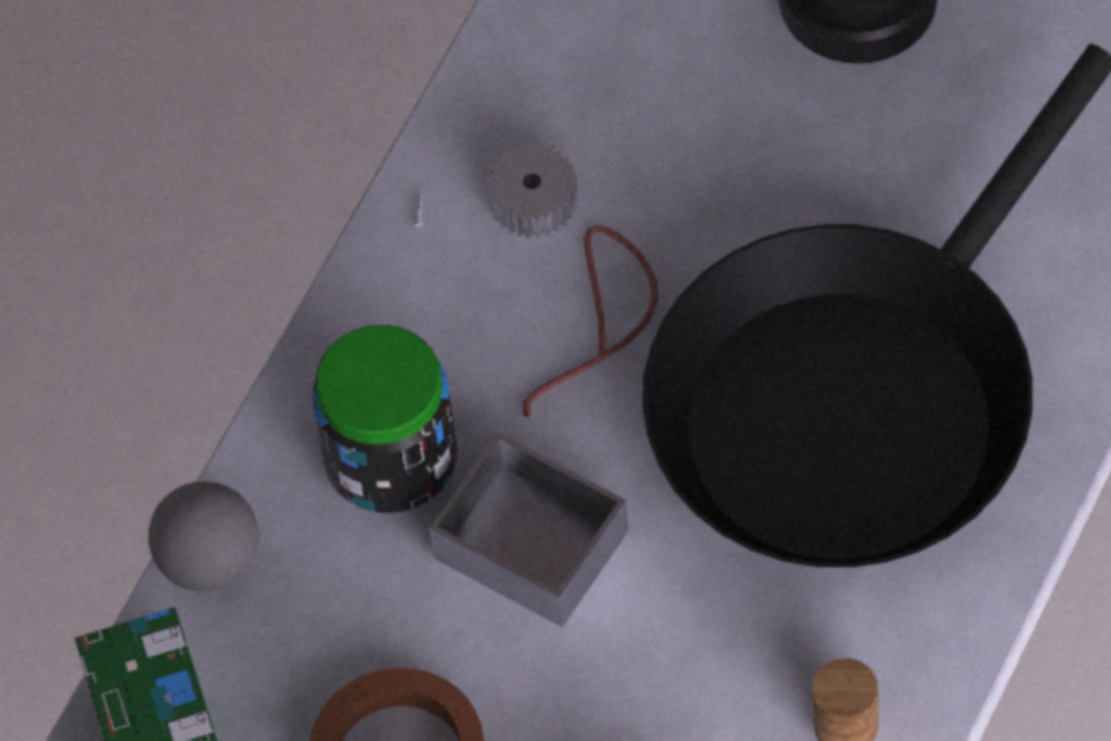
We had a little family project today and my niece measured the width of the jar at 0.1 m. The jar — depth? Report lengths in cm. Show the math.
True size = 10.0 cm (your figure)
Edges: (318, 428), (452, 409)
Size in pixels = √((452 - 318)² + (428 - 409)²) = 135 px
Focal length ≈ 5580 px
Depth = focal length × true size / size in pixels = 5580 × 10.0 / 135 = 413.3 cm
